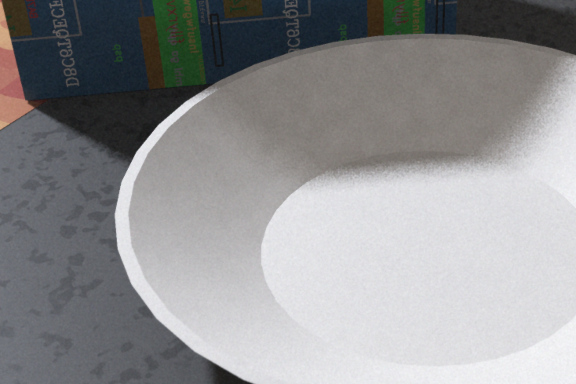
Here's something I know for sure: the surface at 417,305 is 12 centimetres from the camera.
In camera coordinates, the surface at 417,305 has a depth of 12 centimetres.
